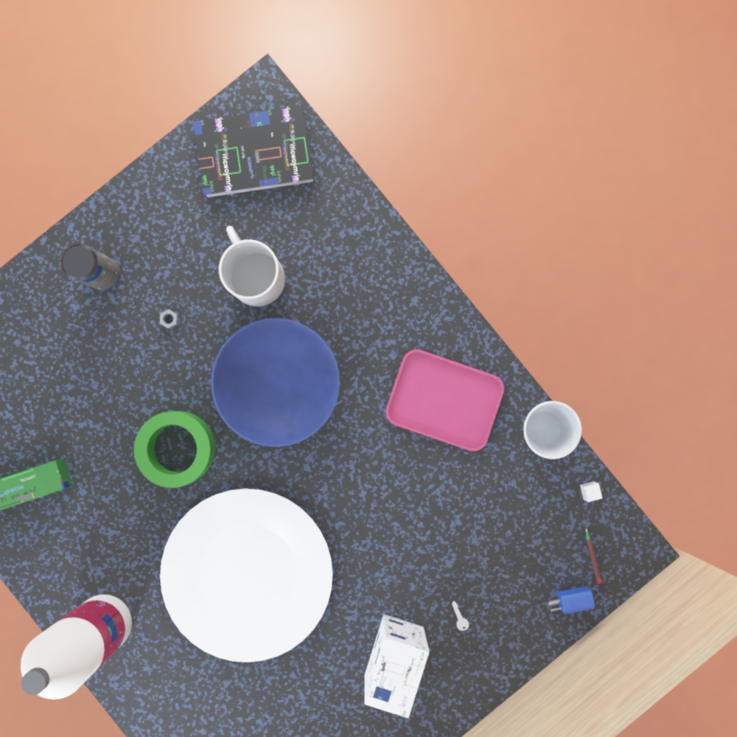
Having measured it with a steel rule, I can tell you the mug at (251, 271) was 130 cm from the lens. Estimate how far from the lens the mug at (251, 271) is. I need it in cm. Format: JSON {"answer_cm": 130}
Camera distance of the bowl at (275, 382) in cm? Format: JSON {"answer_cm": 130}
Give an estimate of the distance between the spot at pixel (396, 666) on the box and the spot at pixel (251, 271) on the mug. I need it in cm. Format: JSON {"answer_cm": 55}
